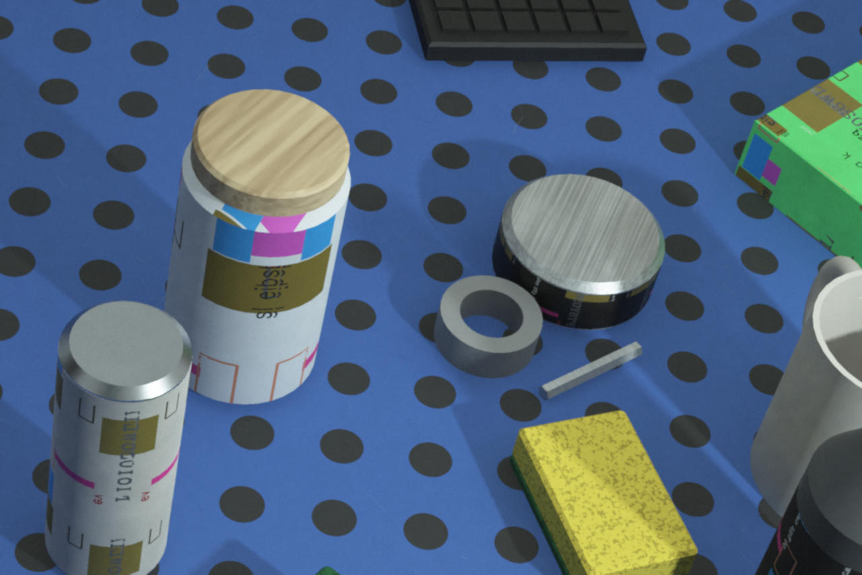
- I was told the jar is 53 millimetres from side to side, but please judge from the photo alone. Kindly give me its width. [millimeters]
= 73
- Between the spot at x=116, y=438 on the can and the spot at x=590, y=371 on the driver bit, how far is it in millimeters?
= 290
